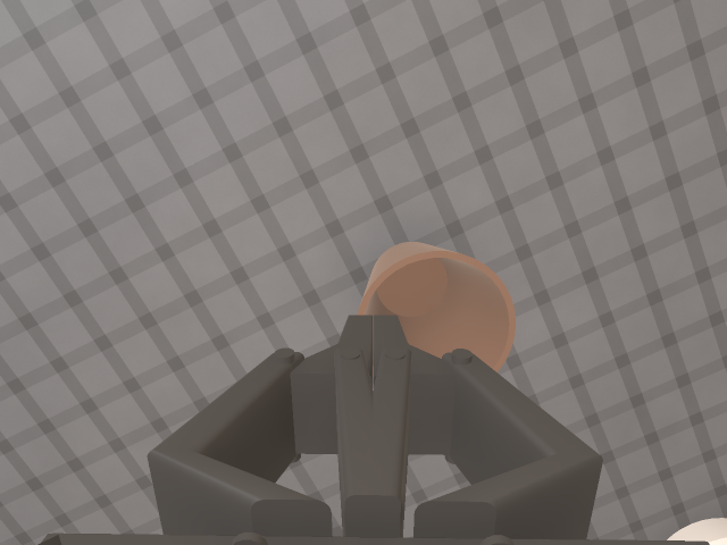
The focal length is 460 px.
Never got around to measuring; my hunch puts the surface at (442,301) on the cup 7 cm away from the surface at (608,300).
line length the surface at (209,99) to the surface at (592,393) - 31 cm
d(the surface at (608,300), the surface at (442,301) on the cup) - 11 cm
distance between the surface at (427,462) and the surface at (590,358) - 13 cm
